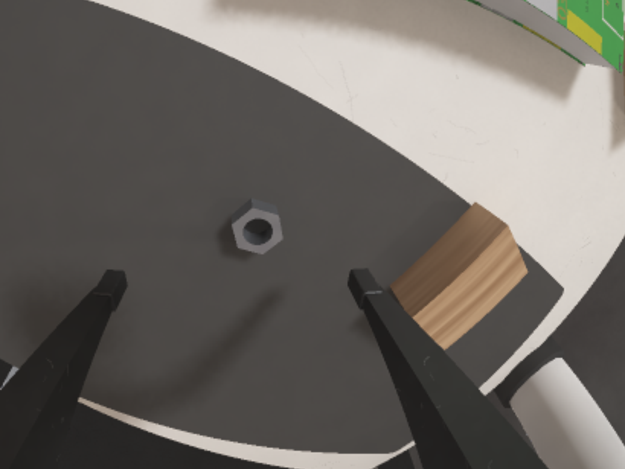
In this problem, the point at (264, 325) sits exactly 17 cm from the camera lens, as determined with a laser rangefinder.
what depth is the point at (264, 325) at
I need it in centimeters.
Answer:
17 cm
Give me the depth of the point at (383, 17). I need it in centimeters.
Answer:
11 cm
